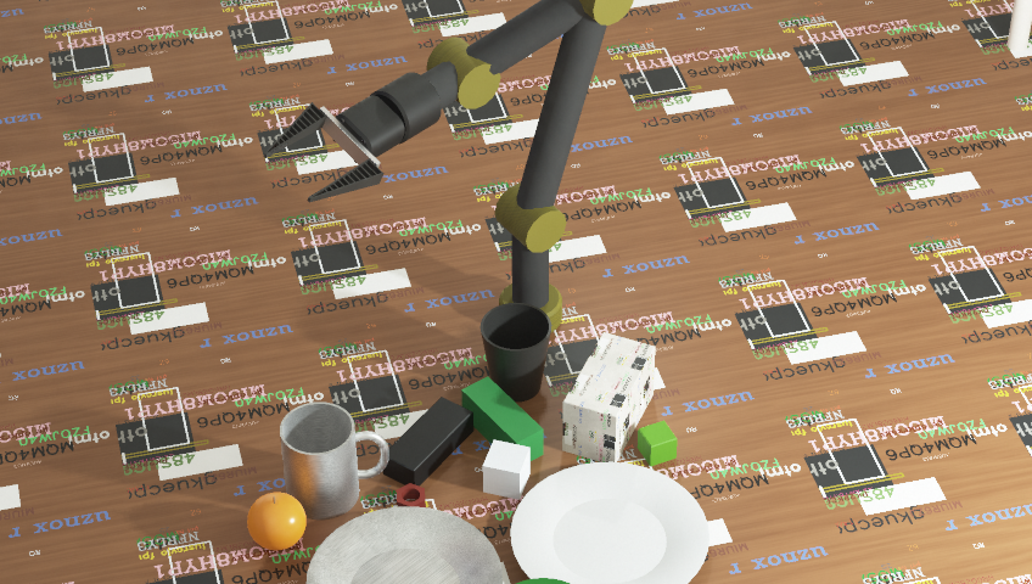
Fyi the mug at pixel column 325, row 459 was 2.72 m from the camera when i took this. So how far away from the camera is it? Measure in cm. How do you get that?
Distance ≈ 272.0 cm (as stated)
So the depth is 272.0 cm.
